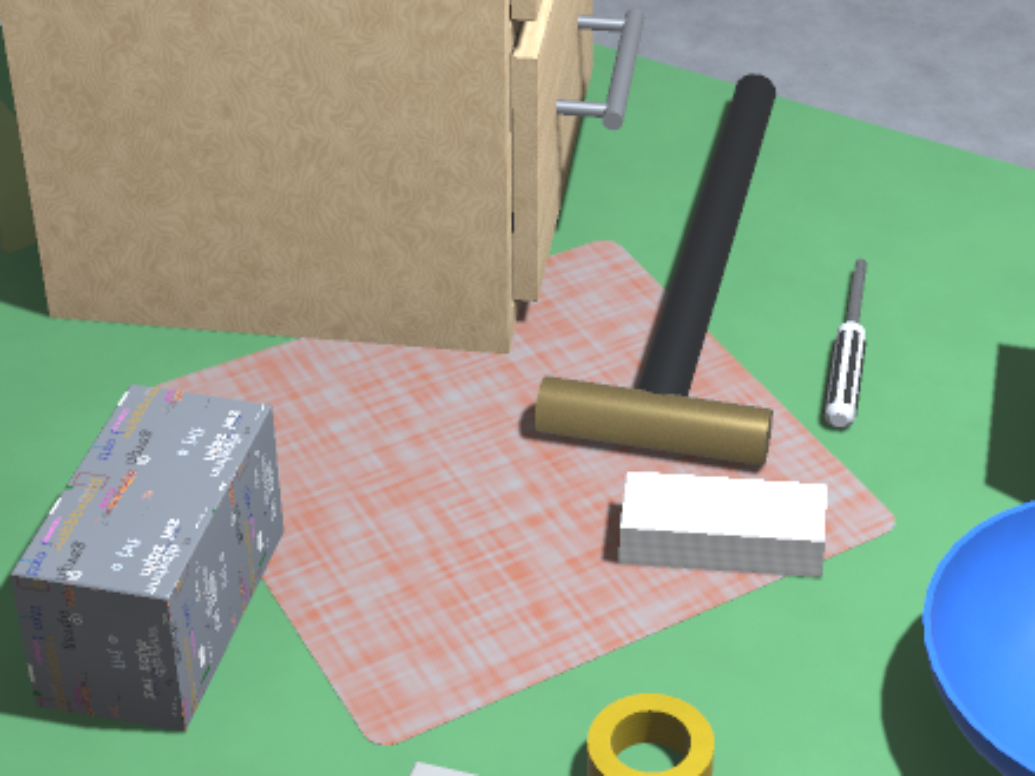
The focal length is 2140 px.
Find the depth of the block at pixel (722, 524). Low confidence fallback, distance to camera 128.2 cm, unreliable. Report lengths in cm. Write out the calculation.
Real size ≈ 4.1 cm
Edges: (720, 570), (726, 480)
Size in the image = √((726 - 720)² + (570 - 480)²) = 90 px
Depth = focal length · real size / size in the image = 2140 · 4.1 / 90 = 97.5 cm
